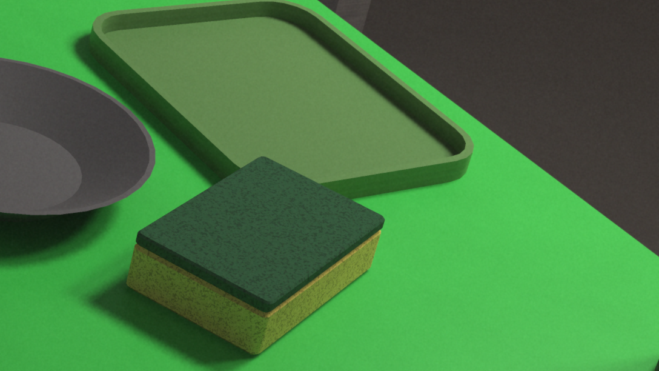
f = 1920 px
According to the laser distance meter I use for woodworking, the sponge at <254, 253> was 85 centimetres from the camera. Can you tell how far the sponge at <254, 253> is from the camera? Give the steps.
Distance = 85.0 cm (as stated)
No estimate is needed, so the answer is 85.0 cm.
